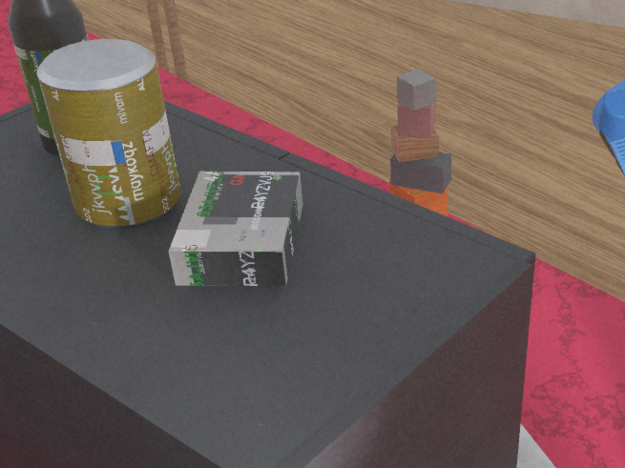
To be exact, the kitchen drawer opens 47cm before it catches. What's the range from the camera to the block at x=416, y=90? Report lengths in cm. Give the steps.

Actual size ≈ 4.1 cm
Edge pixels: (397, 90), (435, 90)
Apparent size = 435 - 397 = 38 px
Focal length ≈ 940 px
Depth = focal length · actual size / apparent size = 940 · 4.1 / 38 = 101.4 cm
